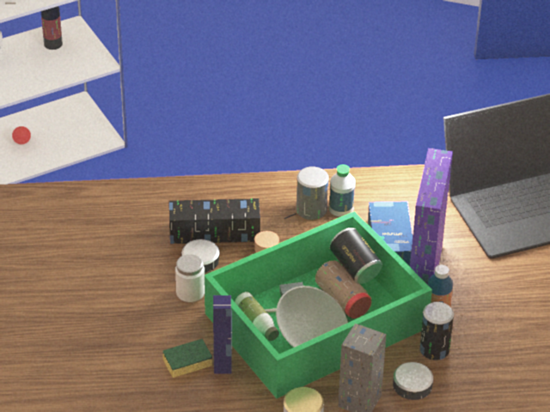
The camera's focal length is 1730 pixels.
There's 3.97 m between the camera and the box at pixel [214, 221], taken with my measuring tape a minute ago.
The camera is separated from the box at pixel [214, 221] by 3.97 m.
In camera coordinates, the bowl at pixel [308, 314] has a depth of 3.8 m.
